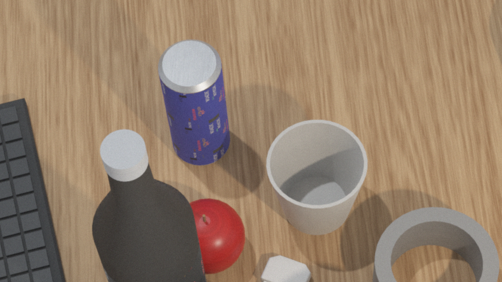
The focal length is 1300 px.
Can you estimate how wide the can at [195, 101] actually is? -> 0.052 meters
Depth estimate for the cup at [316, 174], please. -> 1.166 meters
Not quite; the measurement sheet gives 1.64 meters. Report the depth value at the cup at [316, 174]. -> 1.64 meters
